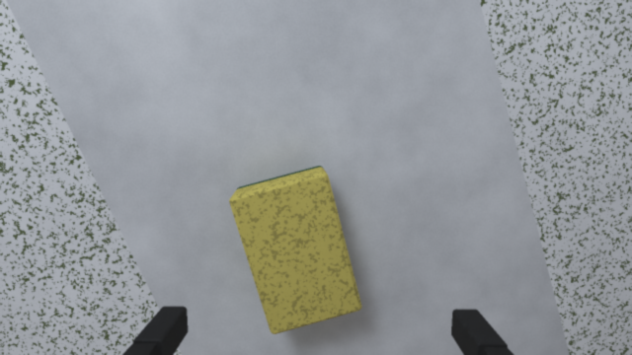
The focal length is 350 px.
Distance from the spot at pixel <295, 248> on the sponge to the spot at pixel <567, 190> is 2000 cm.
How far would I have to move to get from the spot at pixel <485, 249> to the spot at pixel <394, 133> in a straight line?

10.7 cm.

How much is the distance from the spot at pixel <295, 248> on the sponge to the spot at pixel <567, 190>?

2000 cm can't be right. It looks like about 19.4 cm.

